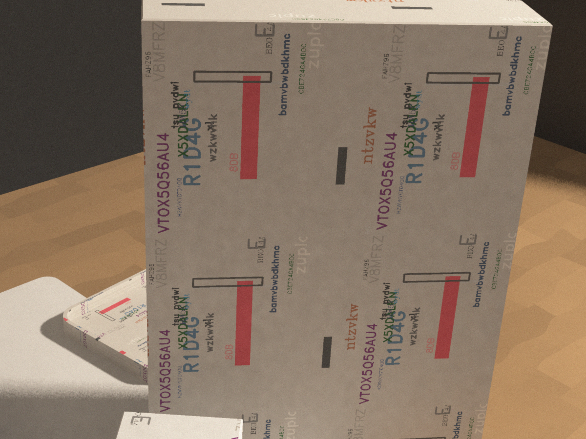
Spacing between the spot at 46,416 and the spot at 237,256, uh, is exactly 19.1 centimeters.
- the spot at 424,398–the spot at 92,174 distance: 48 centimeters
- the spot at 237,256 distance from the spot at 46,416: 19.1 centimeters
